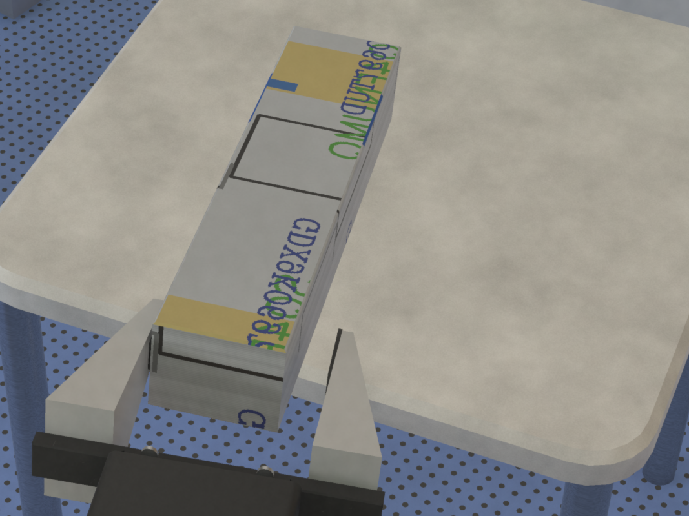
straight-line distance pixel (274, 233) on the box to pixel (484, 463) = 1.1 meters
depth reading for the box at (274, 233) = 0.66 meters
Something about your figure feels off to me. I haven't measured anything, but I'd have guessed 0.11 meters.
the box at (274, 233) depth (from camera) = 0.66 meters
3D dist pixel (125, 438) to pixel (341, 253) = 0.13 meters
